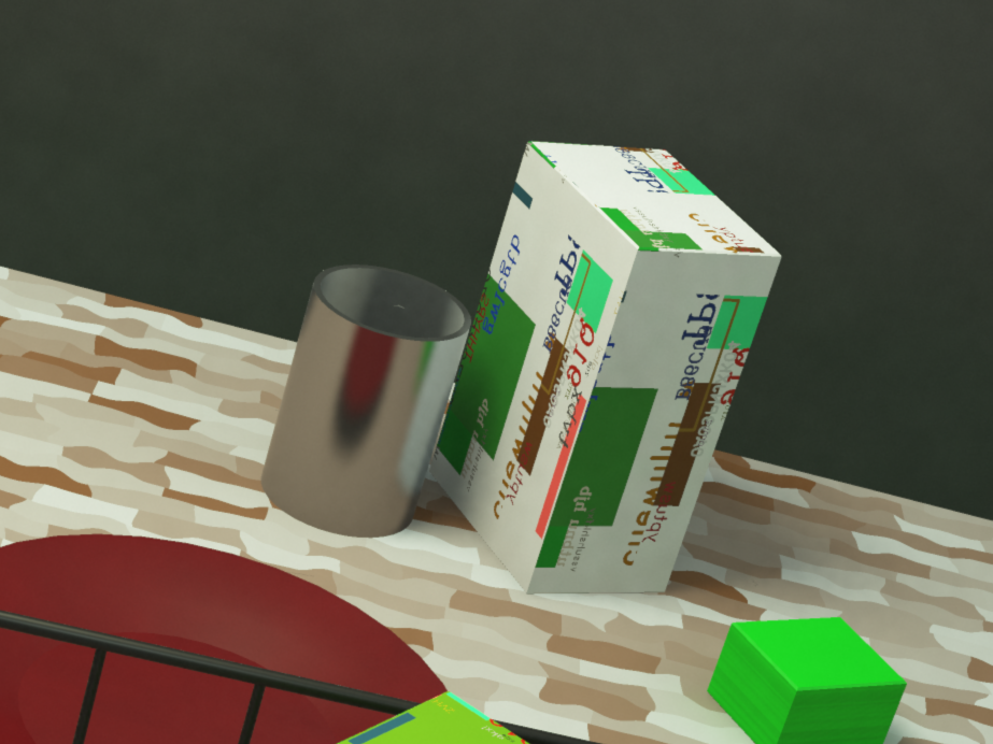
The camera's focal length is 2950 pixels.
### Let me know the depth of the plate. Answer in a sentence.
The distance between the lens and the plate is 106.6 centimeters.

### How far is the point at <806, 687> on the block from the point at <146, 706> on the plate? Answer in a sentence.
The direct distance between the point at <806, 687> on the block and the point at <146, 706> on the plate works out to 25.8 centimeters.

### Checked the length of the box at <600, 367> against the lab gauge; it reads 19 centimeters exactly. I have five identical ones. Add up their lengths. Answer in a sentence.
Going by the figure you gave, it's 95 centimeters.

